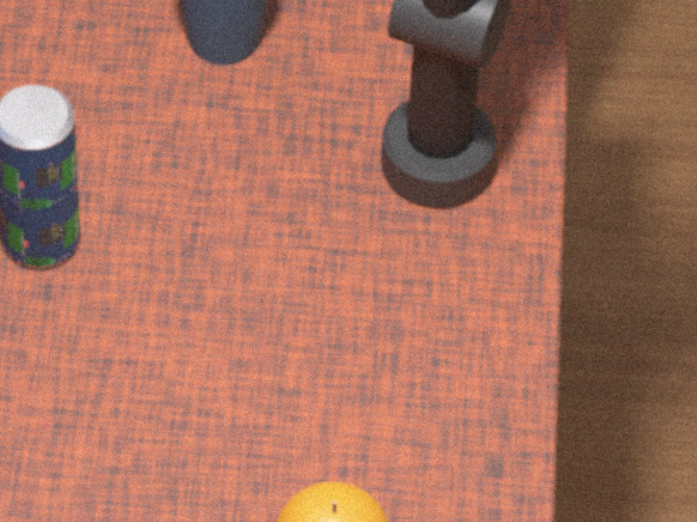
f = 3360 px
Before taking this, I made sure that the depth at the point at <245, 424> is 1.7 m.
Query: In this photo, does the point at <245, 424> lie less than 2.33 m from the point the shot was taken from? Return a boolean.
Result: True
